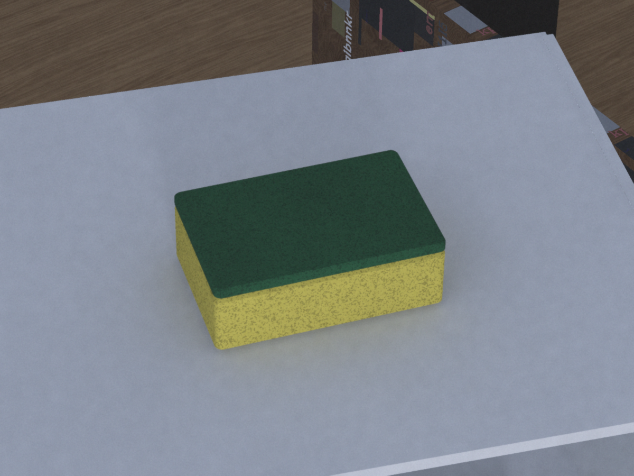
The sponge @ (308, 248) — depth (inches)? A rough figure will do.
The distance from the camera to the sponge @ (308, 248) is 43 inches.
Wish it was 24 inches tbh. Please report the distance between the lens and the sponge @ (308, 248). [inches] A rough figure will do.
The camera sees the sponge @ (308, 248) at a depth of 43 inches.
